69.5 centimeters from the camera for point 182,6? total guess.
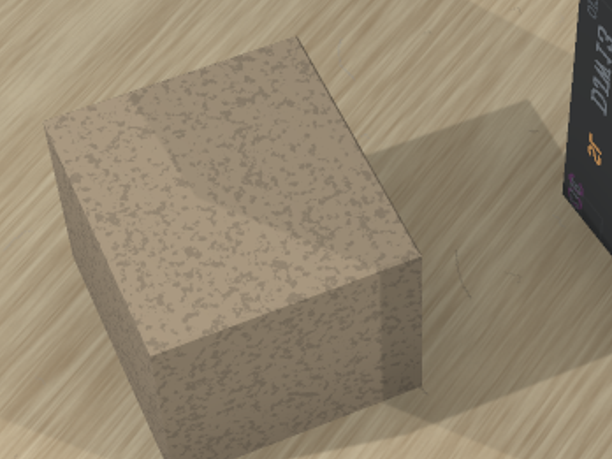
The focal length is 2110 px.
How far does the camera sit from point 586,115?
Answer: approx. 59.4 centimeters
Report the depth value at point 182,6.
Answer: approx. 68.9 centimeters
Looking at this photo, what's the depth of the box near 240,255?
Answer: approx. 54.7 centimeters
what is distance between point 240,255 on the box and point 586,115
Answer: approx. 11.4 centimeters
